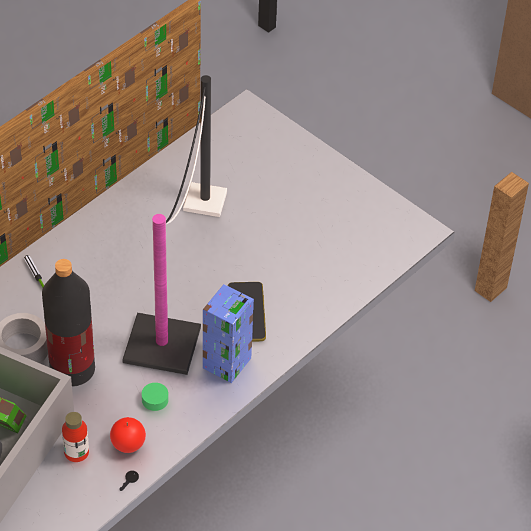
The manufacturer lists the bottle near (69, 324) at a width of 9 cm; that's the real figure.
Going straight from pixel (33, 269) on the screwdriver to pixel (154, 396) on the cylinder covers 42 cm.
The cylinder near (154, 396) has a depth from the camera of 350 cm.
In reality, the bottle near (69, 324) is 9 cm wide.
